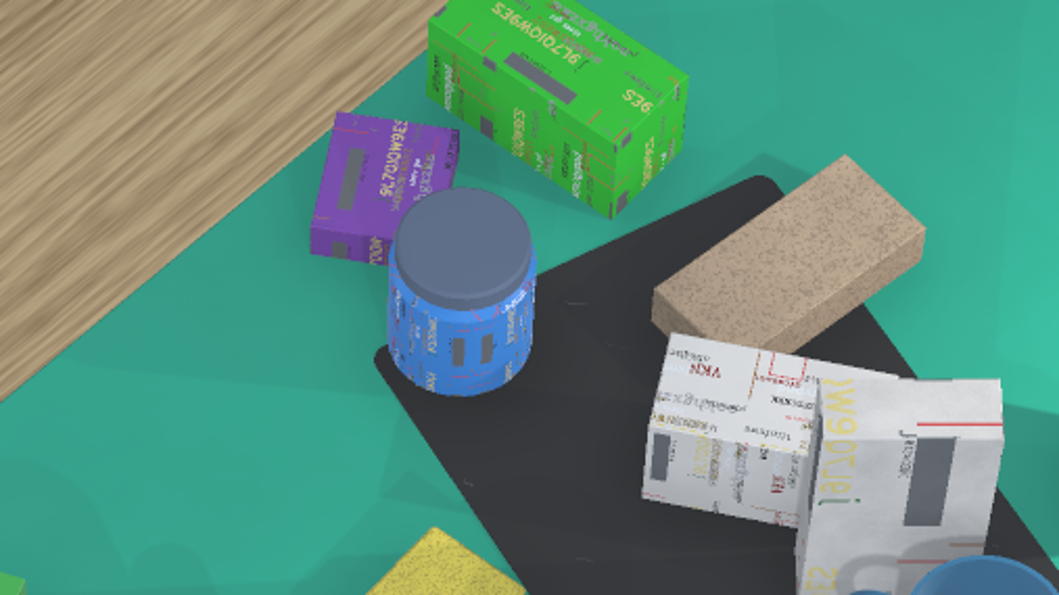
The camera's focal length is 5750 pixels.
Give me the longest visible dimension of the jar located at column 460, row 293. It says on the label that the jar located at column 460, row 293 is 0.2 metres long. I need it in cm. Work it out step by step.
Physical size ≈ 20.0 cm (your figure)
So the length is 20.0 cm.
